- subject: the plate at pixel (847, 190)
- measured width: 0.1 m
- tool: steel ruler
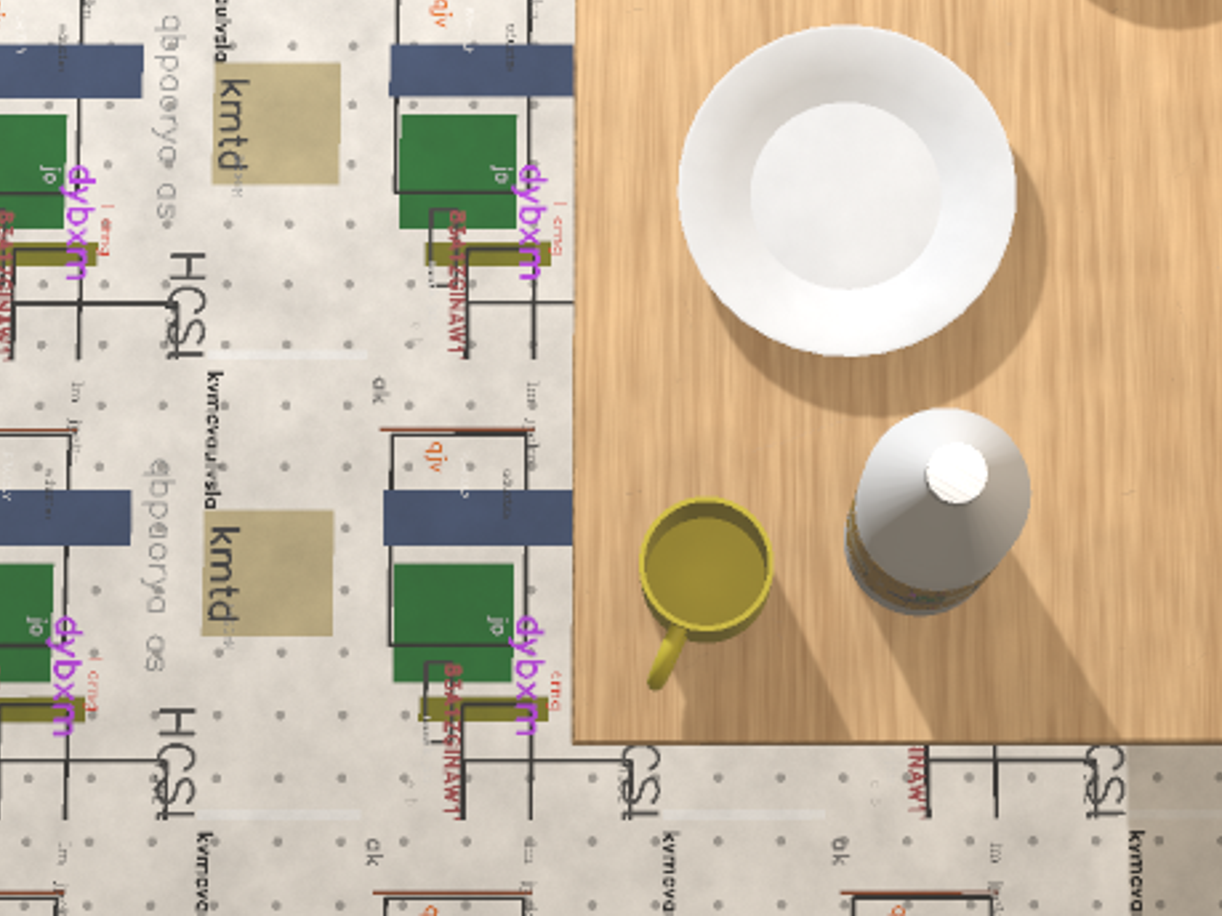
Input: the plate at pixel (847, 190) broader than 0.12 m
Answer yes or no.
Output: No.
